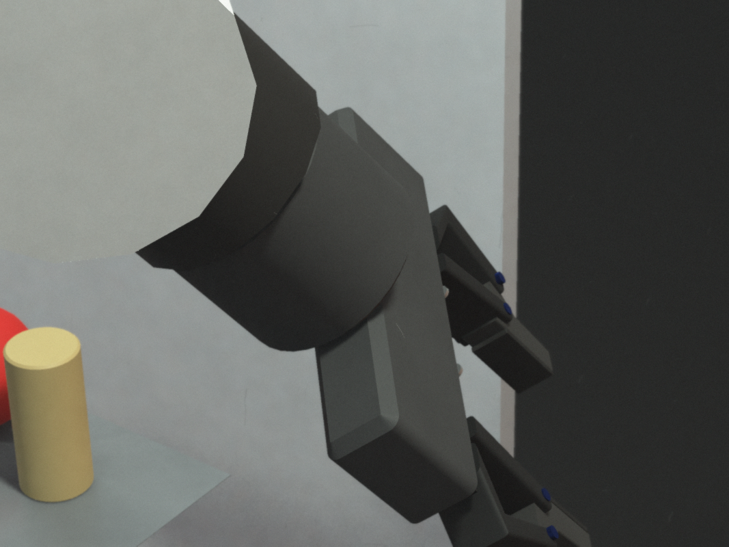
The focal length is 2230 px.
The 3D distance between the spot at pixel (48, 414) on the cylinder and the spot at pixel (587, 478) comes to 1537 millimeters.
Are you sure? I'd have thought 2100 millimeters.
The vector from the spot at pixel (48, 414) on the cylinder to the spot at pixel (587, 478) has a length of 1537 millimeters.
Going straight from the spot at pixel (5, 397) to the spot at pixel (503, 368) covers 326 millimeters.
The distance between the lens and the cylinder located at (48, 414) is 968 millimeters.
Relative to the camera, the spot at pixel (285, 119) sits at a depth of 617 millimeters.
